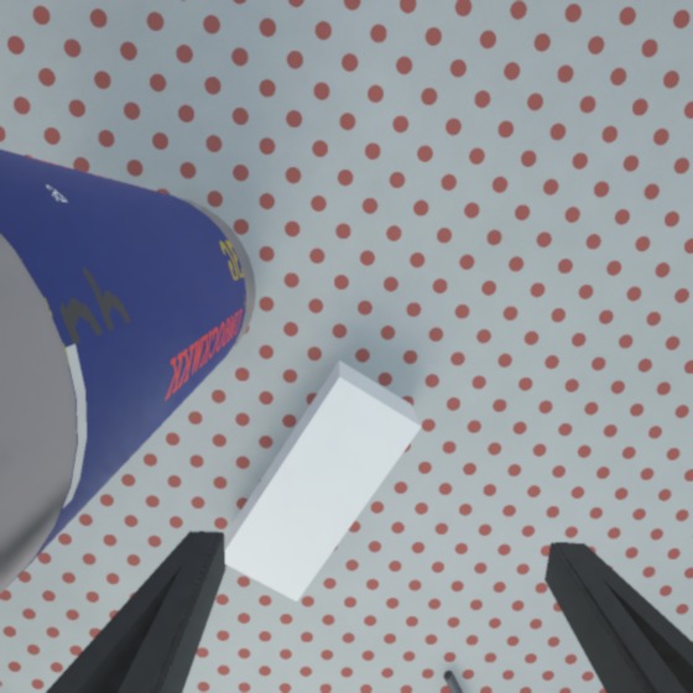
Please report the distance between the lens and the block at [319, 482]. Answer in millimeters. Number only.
133
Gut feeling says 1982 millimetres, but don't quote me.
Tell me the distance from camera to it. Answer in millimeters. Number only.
133
